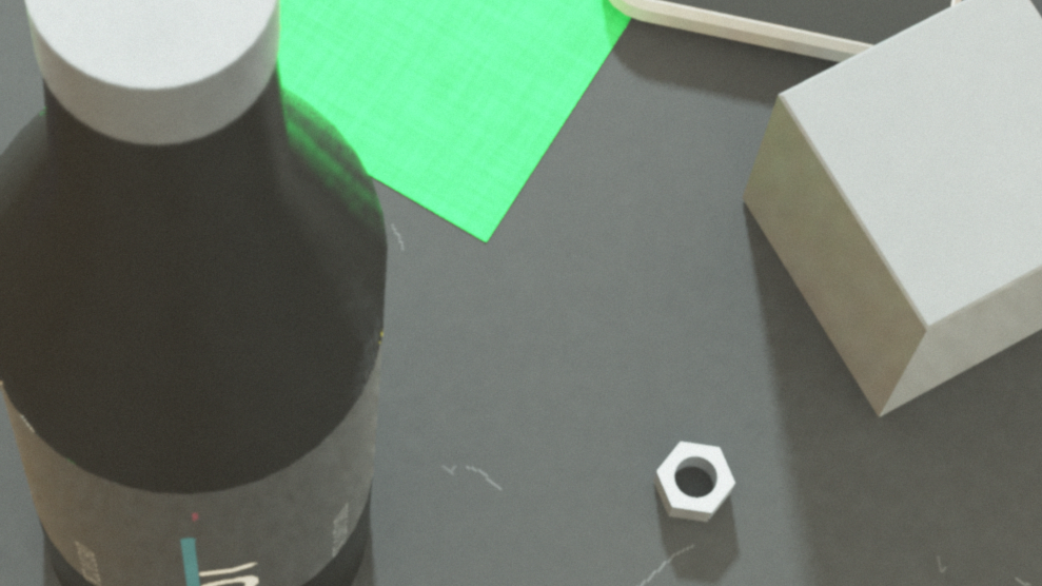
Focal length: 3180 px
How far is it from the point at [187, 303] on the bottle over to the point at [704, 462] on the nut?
Approx. 189 mm.
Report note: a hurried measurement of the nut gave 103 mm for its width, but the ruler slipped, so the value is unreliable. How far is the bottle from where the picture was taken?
Approx. 428 mm.
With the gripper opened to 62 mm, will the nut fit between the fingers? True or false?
True.
